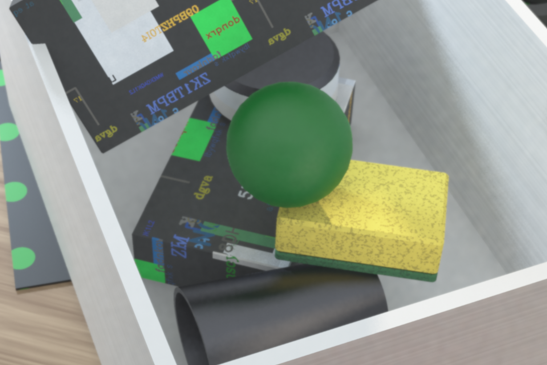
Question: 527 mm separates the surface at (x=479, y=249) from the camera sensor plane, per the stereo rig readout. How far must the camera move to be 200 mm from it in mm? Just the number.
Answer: 327

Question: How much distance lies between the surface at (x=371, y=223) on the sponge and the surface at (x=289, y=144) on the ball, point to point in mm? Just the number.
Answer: 53

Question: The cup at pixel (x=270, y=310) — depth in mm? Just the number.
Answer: 440

